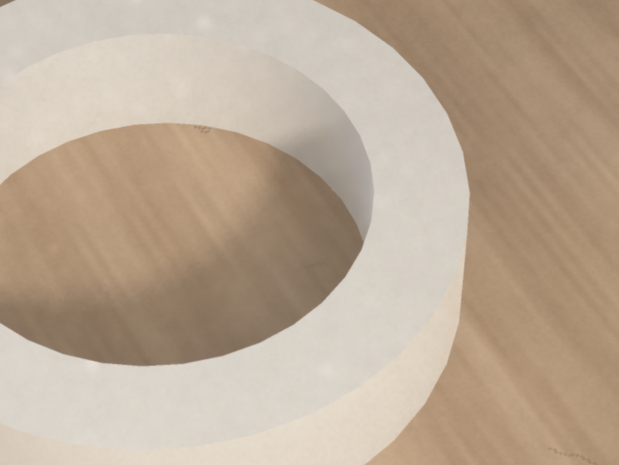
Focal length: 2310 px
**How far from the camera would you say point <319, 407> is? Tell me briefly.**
It's about 369 millimetres away.

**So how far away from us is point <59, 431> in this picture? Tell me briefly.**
366 millimetres.

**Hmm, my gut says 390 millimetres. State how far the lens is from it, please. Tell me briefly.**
I'd say 366 millimetres.

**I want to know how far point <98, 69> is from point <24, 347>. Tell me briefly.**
It's about 71 millimetres.

